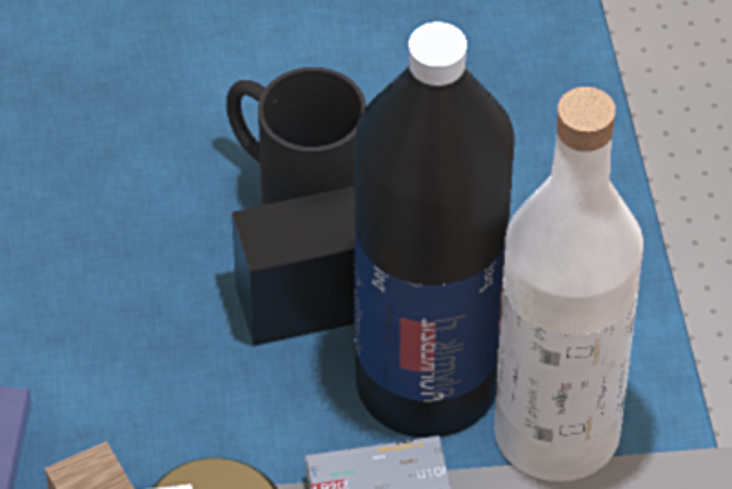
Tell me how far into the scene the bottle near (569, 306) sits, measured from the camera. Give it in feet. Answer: 5.6 ft
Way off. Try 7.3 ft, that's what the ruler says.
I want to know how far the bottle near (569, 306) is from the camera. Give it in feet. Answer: 7.3 ft
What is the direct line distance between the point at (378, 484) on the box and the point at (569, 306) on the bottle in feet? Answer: 0.8 ft
